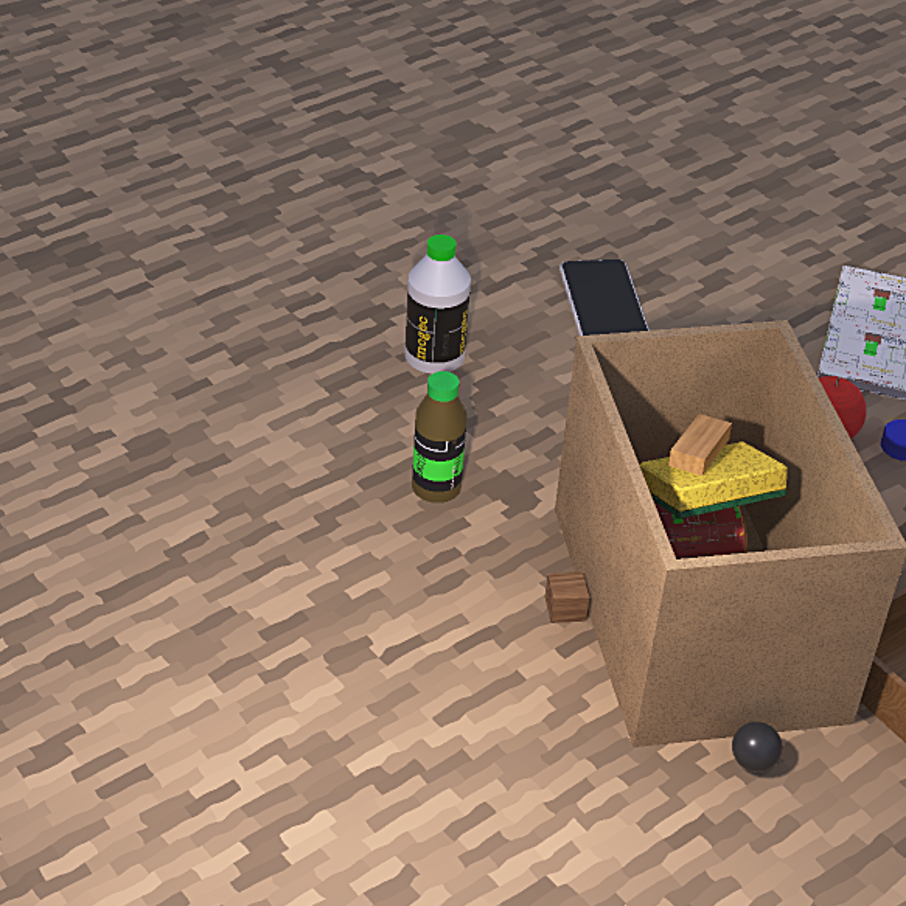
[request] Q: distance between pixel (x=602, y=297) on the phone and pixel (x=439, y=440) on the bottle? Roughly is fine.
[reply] 40 cm.
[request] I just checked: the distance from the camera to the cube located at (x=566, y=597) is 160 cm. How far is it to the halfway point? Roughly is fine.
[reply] 80 cm.
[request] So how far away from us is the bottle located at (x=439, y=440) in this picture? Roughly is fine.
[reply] 168 cm.
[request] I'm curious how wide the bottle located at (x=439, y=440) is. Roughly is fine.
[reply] 5 cm.
